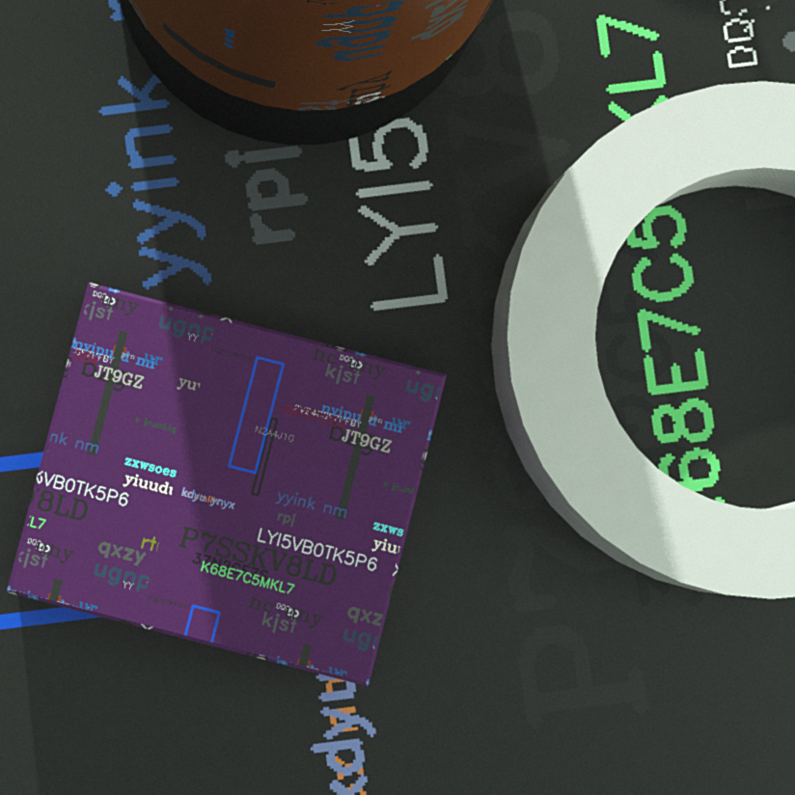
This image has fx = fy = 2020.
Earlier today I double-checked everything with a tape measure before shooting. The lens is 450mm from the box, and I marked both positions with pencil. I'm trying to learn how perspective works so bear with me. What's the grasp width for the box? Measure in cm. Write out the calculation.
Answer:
Depth: about 45.0 cm, as given
Edge pixels: (47, 437), (406, 530)
Apparent size = sqrt((406 - 47)^2 + (530 - 437)^2) = 371 px
Real size = depth * apparent size / focal length = 45.0 * 371 / 2020 = 8.3 cm
